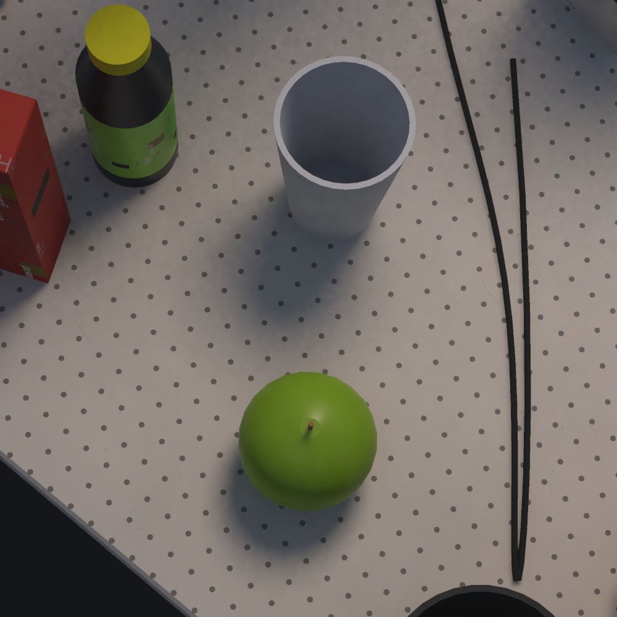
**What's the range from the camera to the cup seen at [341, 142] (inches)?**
I'd estimate 36.9 inches.

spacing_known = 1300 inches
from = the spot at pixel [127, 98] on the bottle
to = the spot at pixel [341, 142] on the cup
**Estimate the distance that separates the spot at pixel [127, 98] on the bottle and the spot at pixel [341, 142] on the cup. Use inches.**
That 1300 inches doesn't fit this picture. I'd estimate 5.5 inches.

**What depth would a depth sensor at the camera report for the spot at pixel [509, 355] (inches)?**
Roughly 36.7 inches from the viewpoint.

